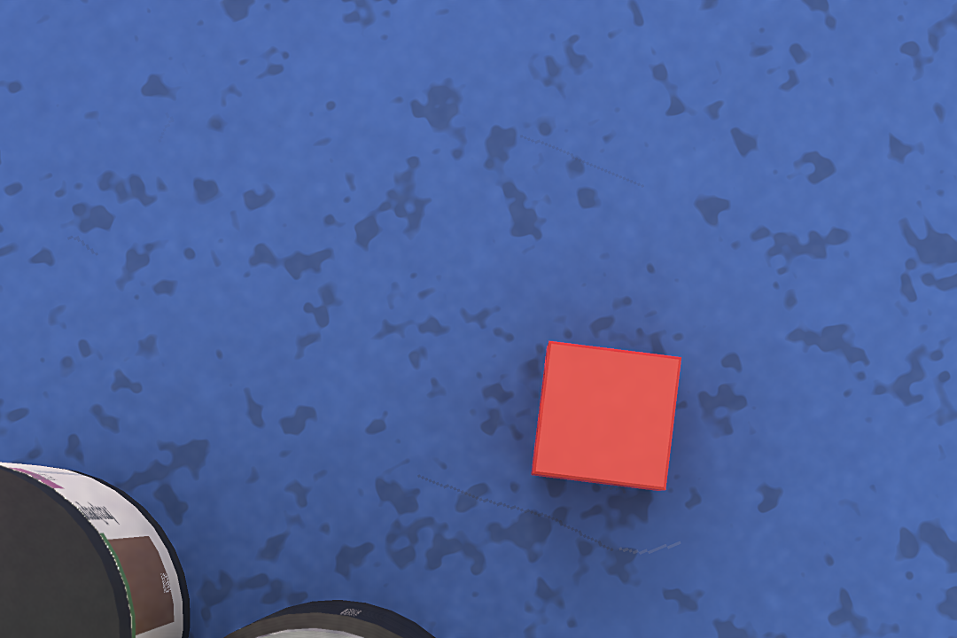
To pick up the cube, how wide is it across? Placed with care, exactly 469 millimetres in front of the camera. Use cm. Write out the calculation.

Depth ≈ 46.9 cm (from the question)
Endpoints: (540, 408), (672, 424)
Span in pixels = √((672 - 540)² + (424 - 408)²) = 133 px
Focal length ≈ 2740 px
Actual span = depth · span in pixels / focal length = 46.9 · 133 / 2740 = 2.3 cm
